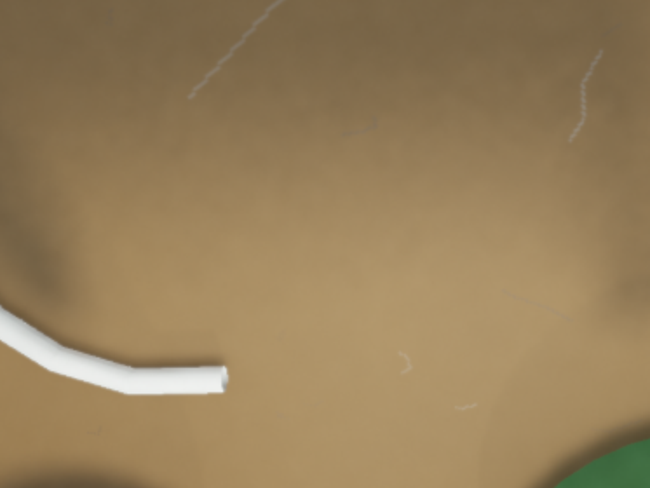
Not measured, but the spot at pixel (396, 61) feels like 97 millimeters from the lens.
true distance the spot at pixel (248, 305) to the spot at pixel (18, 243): 50 millimeters
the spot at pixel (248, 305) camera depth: 154 millimeters
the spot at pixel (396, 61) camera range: 135 millimeters
